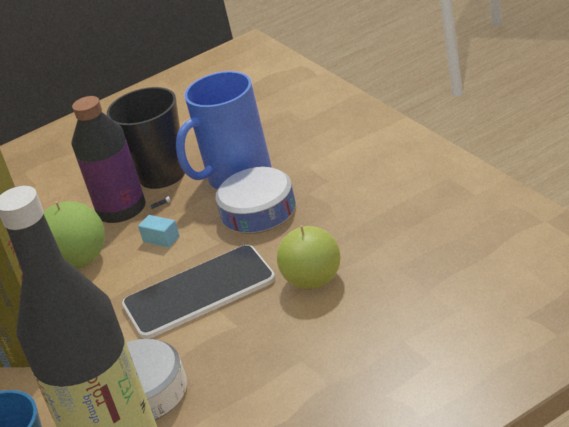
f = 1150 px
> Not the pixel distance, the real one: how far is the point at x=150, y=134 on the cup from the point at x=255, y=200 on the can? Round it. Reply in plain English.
I'd say 16 centimetres.
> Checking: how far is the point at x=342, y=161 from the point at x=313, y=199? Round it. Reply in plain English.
The distance is about 8 centimetres.
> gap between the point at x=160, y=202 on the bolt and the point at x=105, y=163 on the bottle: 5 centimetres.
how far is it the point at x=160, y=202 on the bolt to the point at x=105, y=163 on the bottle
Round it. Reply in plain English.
5 centimetres
